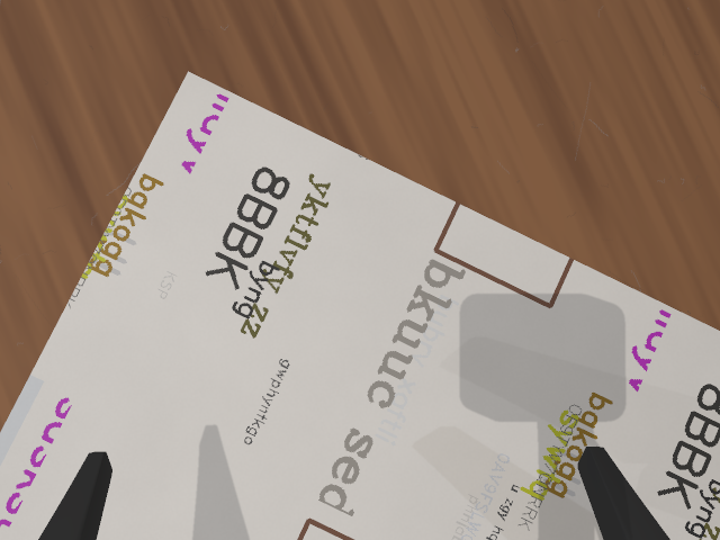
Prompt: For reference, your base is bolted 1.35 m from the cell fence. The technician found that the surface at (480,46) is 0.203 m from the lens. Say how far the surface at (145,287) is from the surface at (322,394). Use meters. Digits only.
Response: 0.062

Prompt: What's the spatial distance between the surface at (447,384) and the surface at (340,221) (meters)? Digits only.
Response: 0.059

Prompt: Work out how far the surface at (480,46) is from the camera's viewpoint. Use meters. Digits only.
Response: 0.203

